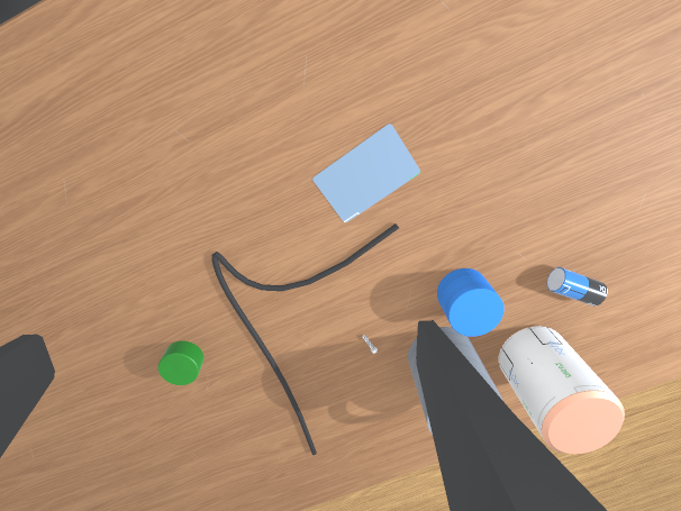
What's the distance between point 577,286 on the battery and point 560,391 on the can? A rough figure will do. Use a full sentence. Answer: Point 577,286 on the battery and point 560,391 on the can are 11 cm apart.
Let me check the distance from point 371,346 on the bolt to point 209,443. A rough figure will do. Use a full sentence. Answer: Taking depth into account, point 371,346 on the bolt and point 209,443 are 24 cm apart.
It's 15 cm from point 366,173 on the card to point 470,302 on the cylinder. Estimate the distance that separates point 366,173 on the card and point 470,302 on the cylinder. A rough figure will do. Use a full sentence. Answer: Taking depth into account, point 366,173 on the card and point 470,302 on the cylinder are 15 cm apart.
